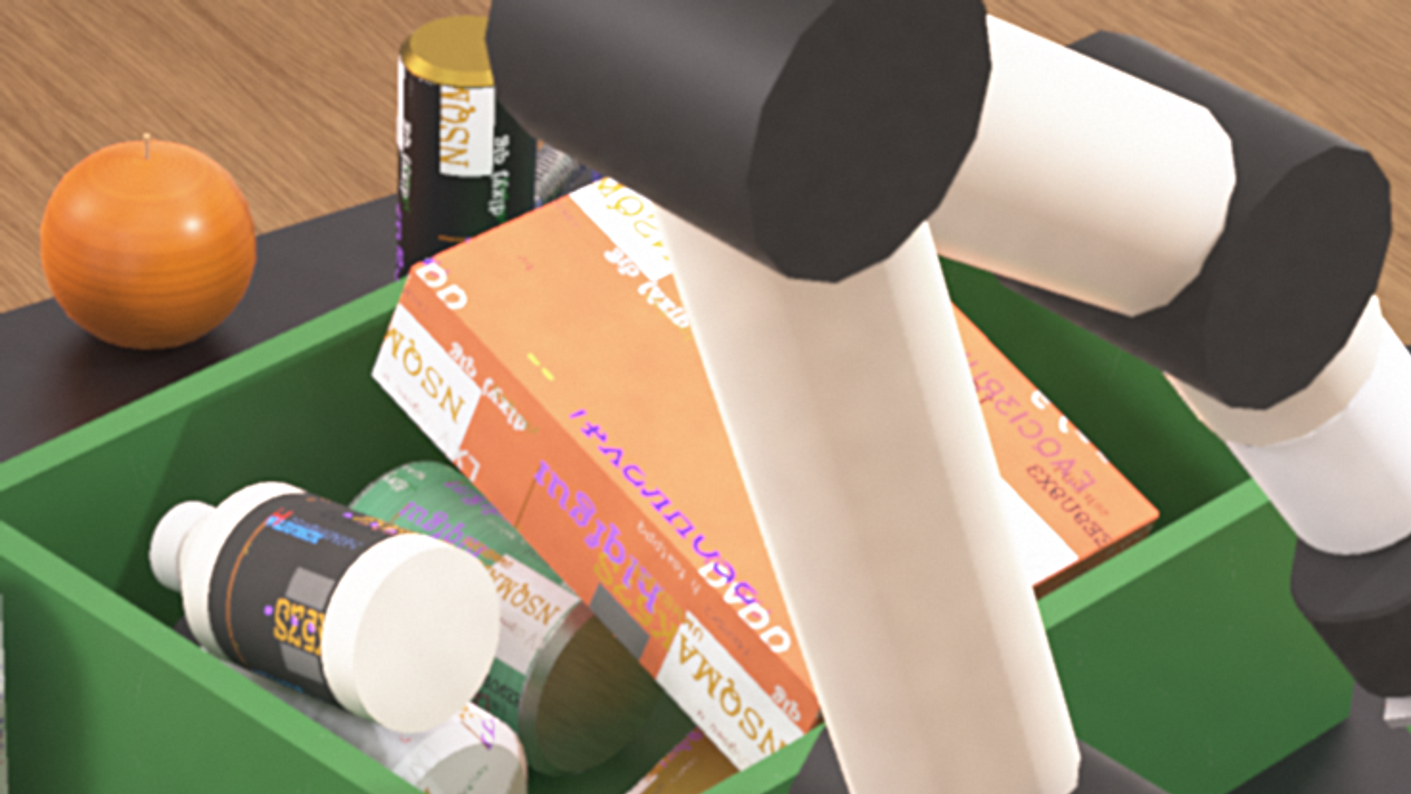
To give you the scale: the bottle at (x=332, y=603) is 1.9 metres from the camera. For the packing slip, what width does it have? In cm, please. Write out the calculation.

Depth ≈ 190.0 cm (given)
Endpoints: (289, 688), (356, 512)
Size in the image = √((356 - 289)² + (688 - 512)²) = 188 px
Focal length ≈ 5290 px
Physical size = depth × size in the image / focal length = 190.0 × 188 / 5290 = 6.8 cm
